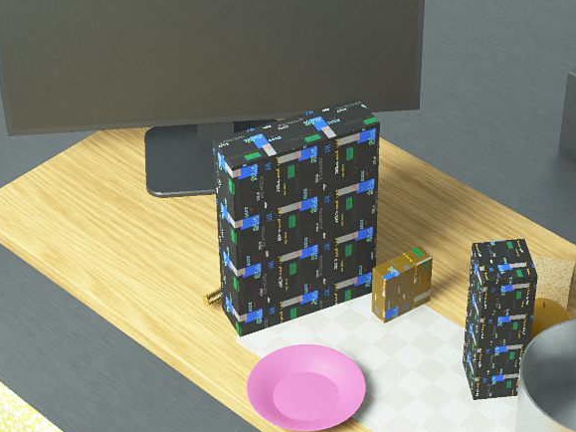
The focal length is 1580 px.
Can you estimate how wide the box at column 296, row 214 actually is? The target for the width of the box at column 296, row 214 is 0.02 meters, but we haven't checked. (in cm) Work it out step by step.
Distance from the camera: about 205.9 cm
Edges: (217, 222), (376, 213)
Apparent size = sqrt((376 - 217)^2 + (222 - 213)^2) = 159 px
Physical size = distance from the camera * apparent size / focal length = 205.9 * 159 / 1580 = 20.7 cm
